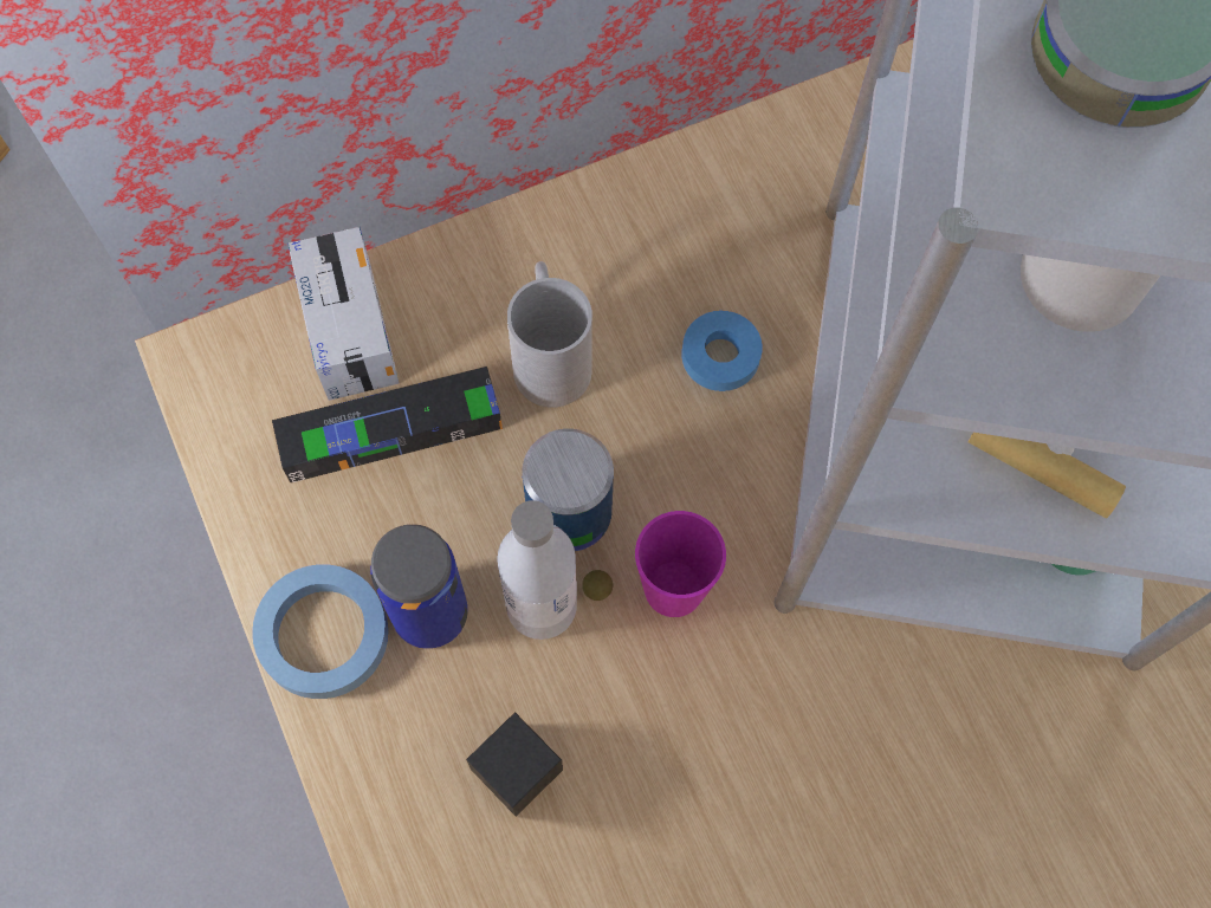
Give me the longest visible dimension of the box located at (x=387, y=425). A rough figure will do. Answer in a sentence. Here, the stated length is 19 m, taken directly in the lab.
Roughly 19 cm. The 19 m figure must have the wrong number or unit.
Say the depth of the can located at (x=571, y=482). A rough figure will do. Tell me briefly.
Maybe 122 cm.
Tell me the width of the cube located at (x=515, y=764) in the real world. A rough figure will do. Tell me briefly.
Roughly 6 cm.
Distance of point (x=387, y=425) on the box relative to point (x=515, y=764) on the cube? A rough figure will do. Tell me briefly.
About 32 cm.
